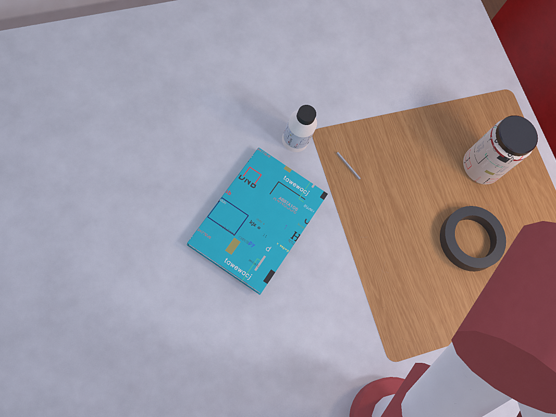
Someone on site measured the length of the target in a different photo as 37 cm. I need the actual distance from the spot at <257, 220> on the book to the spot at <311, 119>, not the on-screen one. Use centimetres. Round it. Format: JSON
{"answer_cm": 19}
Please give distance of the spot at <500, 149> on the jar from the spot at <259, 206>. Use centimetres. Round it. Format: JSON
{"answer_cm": 40}
